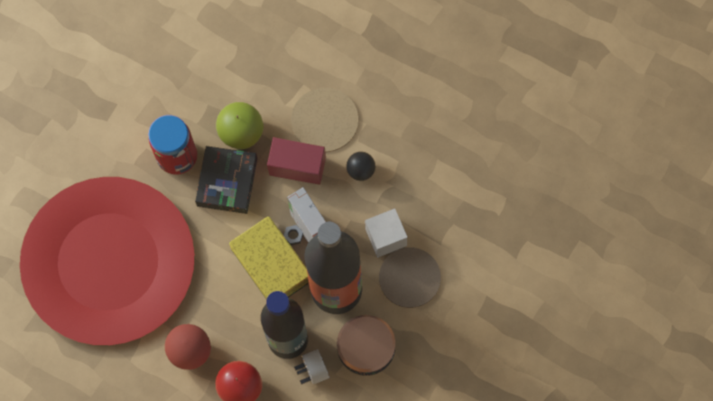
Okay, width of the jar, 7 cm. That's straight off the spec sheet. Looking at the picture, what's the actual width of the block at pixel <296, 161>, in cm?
6 cm
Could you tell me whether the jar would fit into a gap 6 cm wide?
no
